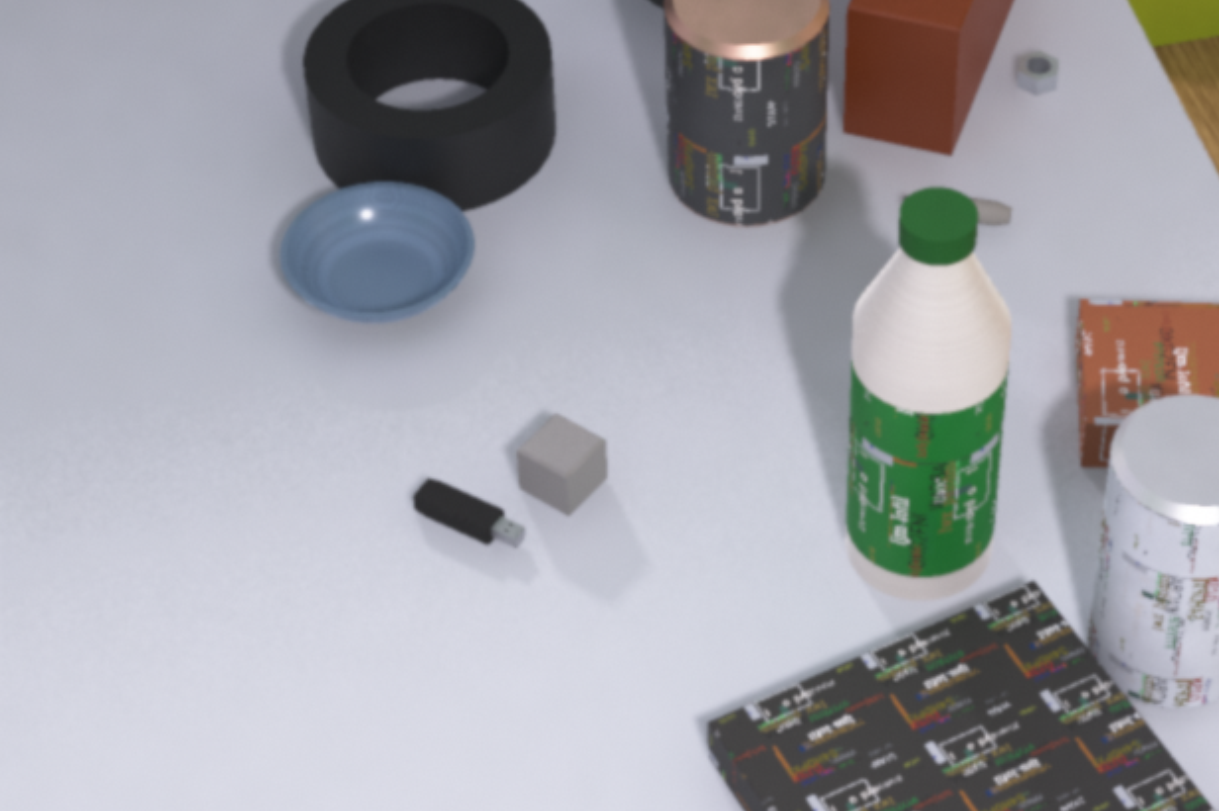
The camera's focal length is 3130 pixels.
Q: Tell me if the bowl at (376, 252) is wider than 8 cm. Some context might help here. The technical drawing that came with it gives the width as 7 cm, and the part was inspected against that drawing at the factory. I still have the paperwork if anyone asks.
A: no
